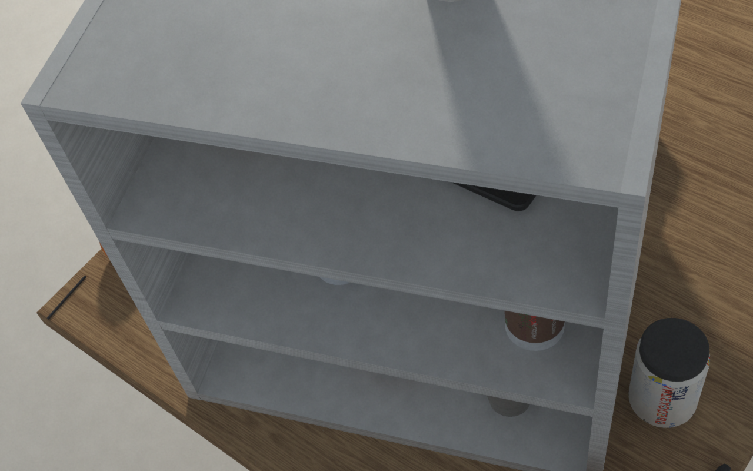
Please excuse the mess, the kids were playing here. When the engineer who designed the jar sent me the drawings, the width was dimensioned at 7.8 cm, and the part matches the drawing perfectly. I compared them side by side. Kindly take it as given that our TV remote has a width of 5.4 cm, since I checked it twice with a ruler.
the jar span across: 7.8 cm.
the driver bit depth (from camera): 144.5 cm.
